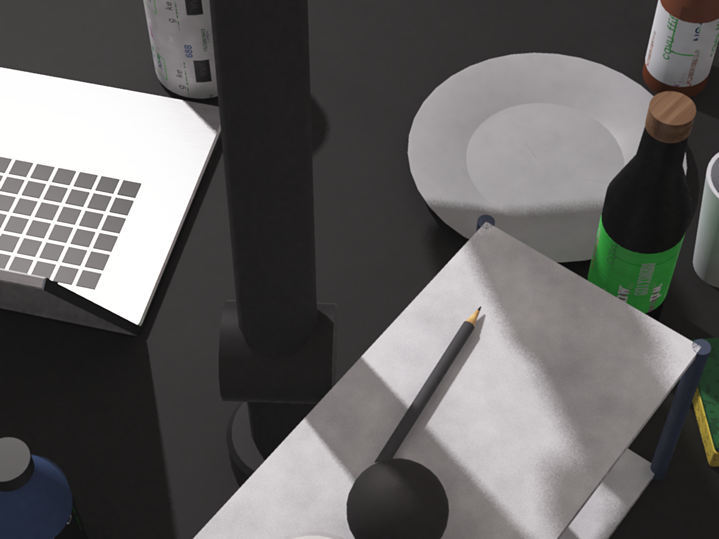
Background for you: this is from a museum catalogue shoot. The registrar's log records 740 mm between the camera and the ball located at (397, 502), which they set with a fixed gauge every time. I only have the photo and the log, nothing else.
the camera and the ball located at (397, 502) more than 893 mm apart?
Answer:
No.
